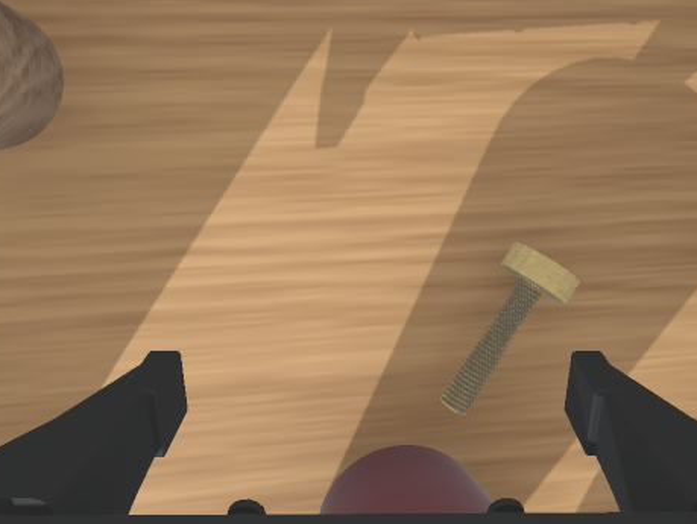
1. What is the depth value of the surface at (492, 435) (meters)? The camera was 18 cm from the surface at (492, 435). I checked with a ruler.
0.18 metres
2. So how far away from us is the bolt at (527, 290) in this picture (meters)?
0.161 metres
